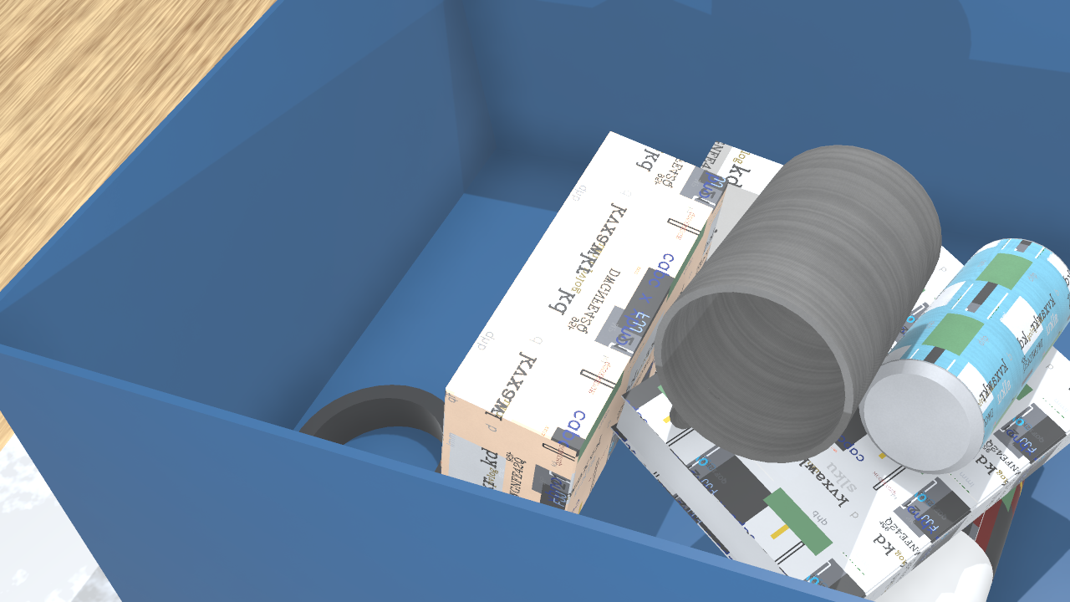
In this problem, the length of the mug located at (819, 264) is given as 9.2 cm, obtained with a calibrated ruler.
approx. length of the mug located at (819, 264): 9.2 cm
